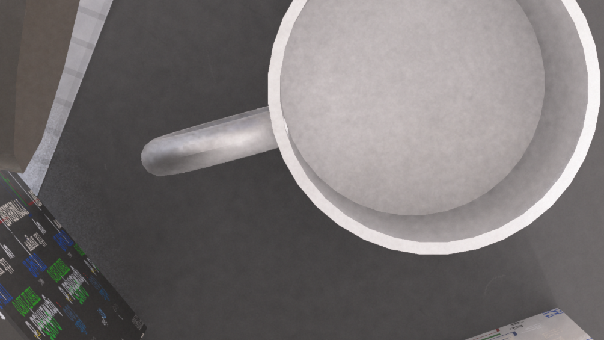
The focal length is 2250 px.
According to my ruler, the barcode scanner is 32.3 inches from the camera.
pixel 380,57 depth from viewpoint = 25.7 inches
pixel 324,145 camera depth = 25.7 inches
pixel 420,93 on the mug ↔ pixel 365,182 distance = 1.2 inches
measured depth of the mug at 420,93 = 25.7 inches
